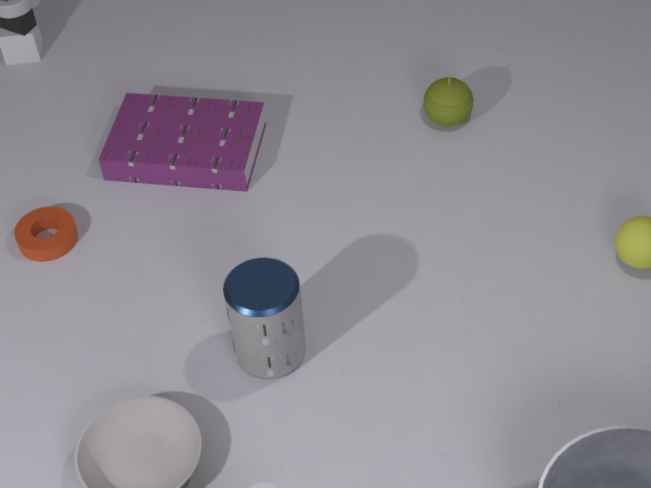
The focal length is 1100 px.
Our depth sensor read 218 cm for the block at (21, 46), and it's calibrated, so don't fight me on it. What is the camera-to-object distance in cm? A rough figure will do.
218 cm
